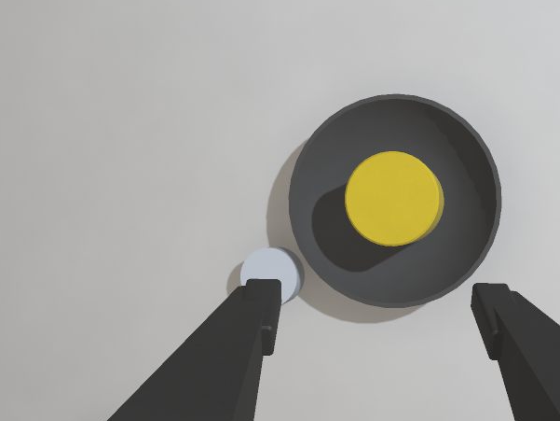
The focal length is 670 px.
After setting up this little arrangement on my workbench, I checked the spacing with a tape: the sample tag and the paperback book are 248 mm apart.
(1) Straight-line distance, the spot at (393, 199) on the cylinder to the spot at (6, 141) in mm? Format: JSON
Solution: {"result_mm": 309}
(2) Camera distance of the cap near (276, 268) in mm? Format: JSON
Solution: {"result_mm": 433}
